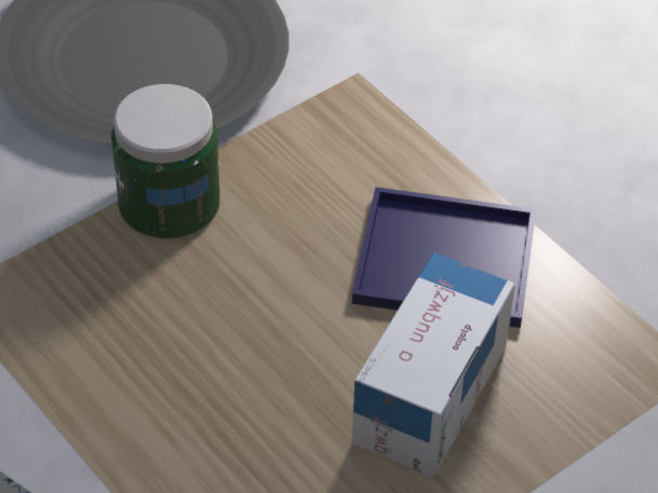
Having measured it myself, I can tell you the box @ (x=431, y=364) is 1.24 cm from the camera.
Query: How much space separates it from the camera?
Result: About 1.24 metres, going by the photo. Is 1.24 cm a typo?
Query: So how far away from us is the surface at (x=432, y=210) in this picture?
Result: 1.44 metres
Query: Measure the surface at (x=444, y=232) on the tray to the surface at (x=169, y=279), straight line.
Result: 0.22 metres
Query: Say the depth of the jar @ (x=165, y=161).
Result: 1.35 metres
